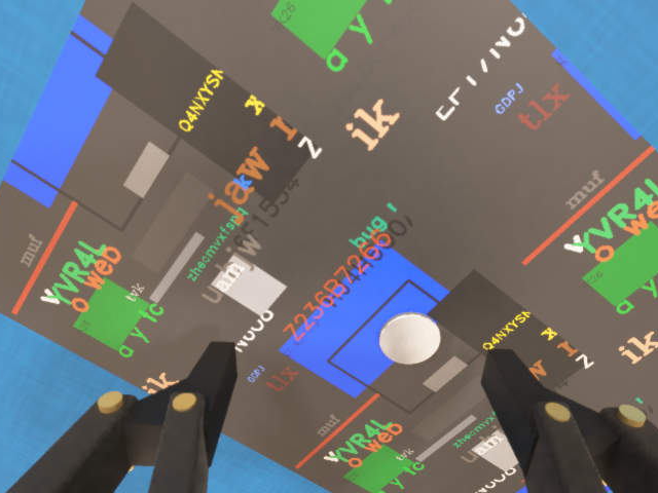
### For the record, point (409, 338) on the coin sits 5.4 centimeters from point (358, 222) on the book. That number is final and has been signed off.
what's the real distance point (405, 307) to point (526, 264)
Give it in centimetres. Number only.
4.8

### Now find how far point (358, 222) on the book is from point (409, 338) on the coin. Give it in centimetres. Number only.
5.4

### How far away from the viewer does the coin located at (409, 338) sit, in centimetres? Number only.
17.2

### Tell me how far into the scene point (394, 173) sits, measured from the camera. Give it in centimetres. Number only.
14.6

